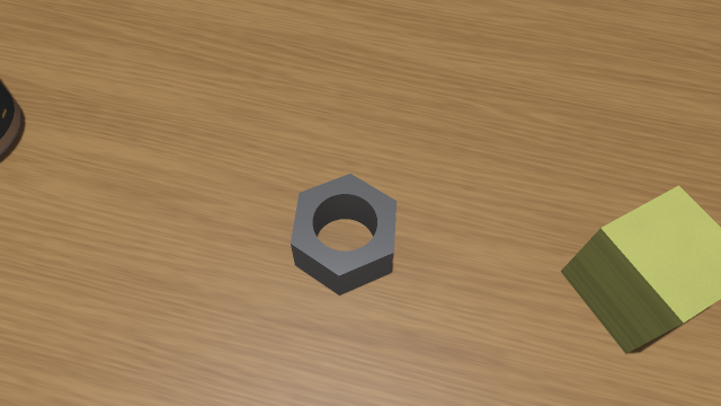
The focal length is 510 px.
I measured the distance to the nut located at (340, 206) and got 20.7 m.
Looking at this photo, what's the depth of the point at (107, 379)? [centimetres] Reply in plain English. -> That's 18 cm.
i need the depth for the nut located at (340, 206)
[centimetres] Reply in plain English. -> It looks closer to 20.7 cm, so I'd double-check that 20.7 m.
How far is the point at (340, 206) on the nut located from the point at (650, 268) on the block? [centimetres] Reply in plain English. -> The distance is about 11.3 cm.
